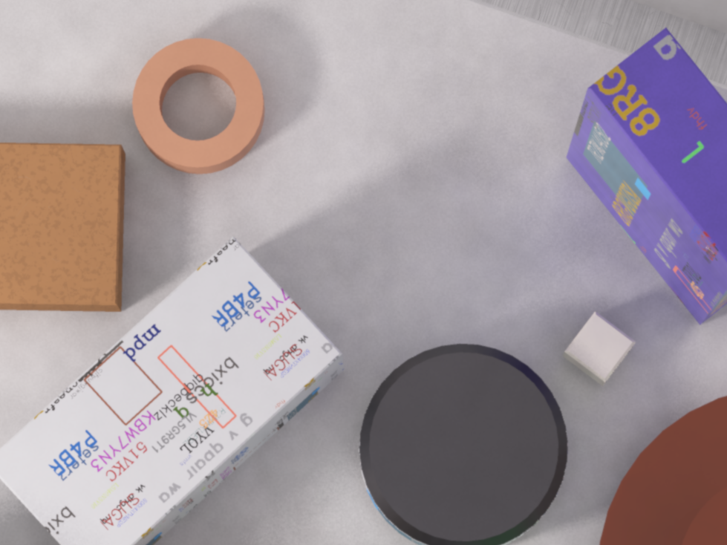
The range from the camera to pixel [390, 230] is 5 ft.
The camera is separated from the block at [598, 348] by 5 ft.
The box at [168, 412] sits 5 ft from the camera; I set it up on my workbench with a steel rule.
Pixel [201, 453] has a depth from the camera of 5 ft.
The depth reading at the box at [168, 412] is 5 ft.
